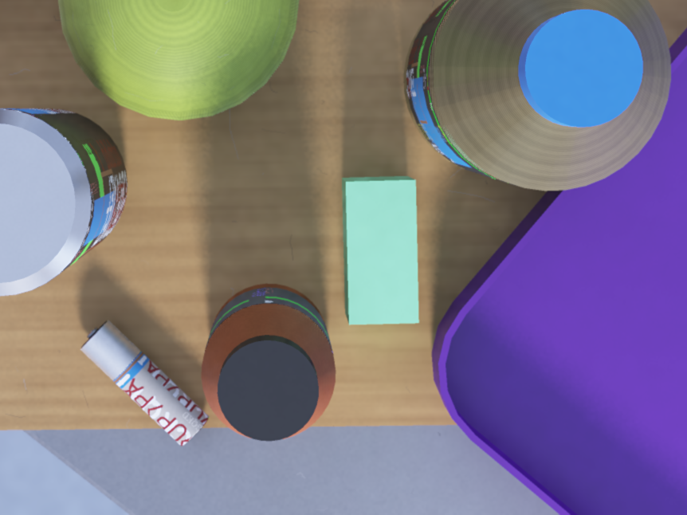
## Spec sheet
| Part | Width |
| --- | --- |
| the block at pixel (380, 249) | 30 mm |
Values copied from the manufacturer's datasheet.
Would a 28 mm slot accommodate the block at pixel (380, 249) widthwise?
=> No.
